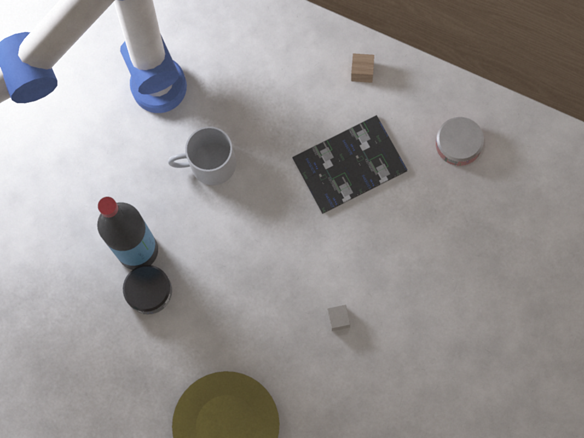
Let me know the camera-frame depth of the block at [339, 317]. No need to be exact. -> 2.2 m
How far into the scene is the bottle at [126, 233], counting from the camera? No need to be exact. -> 2.1 m
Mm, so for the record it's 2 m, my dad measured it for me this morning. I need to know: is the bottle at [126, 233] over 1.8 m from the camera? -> Yes
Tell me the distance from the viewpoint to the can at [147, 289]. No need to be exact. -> 2.1 m
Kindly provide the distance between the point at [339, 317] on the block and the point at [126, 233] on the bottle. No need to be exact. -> 0.4 m
